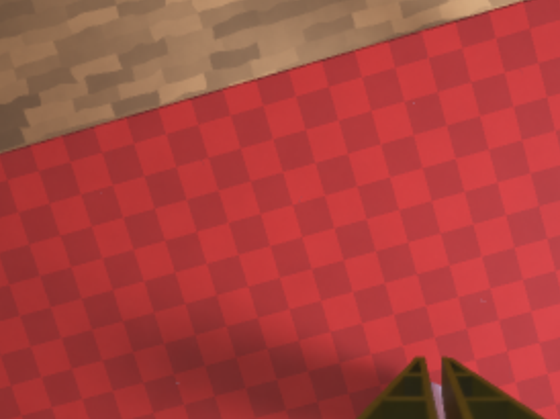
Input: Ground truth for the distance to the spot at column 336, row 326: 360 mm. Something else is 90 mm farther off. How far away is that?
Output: 450 mm.
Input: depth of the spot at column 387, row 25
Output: About 1019 mm.
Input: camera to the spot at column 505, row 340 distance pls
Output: About 332 mm.
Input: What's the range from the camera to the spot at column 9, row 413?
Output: About 421 mm.
